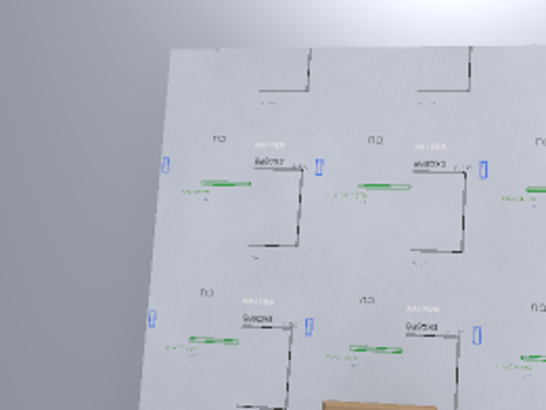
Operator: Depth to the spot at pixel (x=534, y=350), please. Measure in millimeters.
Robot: 206 mm.
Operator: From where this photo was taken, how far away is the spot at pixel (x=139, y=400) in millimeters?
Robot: About 234 mm from the camera.
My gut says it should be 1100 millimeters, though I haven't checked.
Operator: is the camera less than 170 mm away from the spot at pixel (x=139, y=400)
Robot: No
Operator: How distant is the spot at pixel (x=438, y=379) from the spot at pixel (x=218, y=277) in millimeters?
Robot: About 74 mm.
